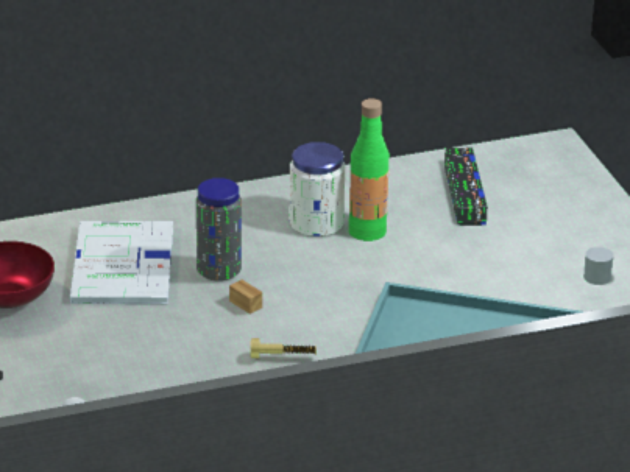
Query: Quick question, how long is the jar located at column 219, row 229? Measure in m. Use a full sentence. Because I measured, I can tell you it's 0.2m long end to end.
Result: The true length of the jar located at column 219, row 229, not its pixel size, is 0.2m.
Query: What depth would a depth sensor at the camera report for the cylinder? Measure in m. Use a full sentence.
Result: Seen from the camera, the cylinder lies at a depth of 4.84m.
